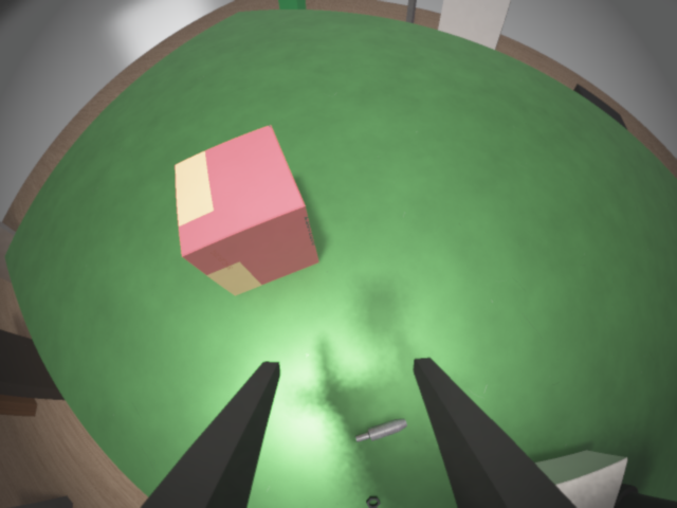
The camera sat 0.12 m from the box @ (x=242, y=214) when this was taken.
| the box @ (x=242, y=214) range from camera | 0.12 m |
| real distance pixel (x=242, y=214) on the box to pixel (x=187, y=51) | 0.51 m |
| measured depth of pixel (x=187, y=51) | 0.37 m |
